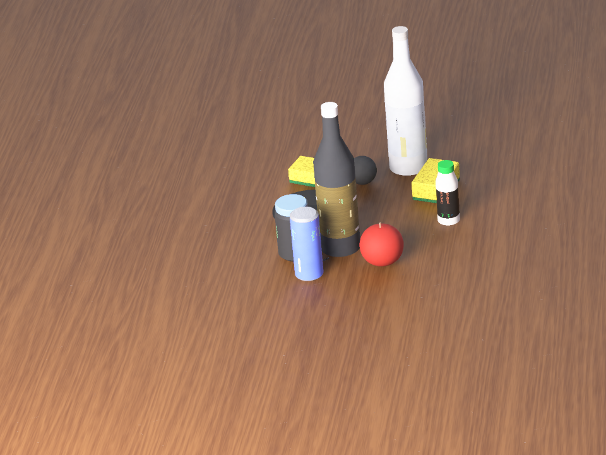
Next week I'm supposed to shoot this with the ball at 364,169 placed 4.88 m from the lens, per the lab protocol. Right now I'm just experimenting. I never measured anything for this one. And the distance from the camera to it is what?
4.99 m
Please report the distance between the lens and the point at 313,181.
5.02 m
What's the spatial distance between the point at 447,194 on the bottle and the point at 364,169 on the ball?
0.22 m
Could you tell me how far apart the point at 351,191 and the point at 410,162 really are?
0.31 m
